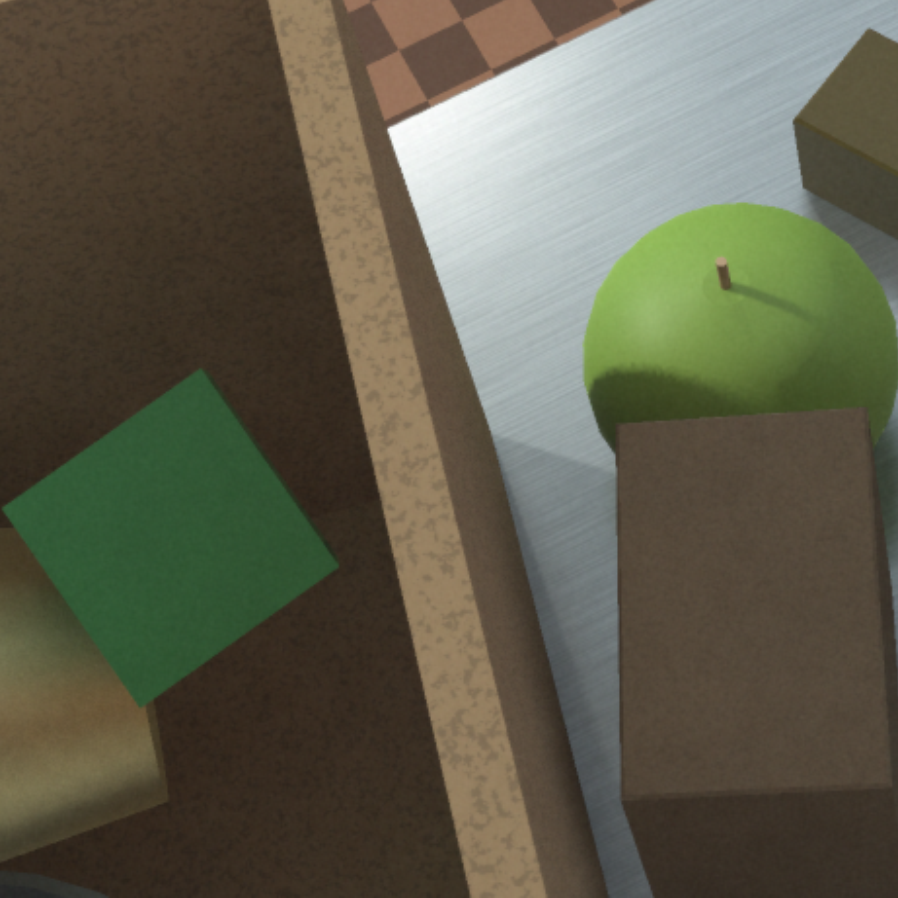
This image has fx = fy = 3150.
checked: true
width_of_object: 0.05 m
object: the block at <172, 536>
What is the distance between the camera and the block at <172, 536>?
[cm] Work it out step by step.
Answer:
Real size = 5.0 cm (from the question)
Opposite edges: (70, 608), (274, 465)
Size in the image = sqrt((274 - 70)^2 + (608 - 465)^2) = 249 px
Distance = focal length * real size / size in the image = 3150 * 5.0 / 249 = 63.3 cm
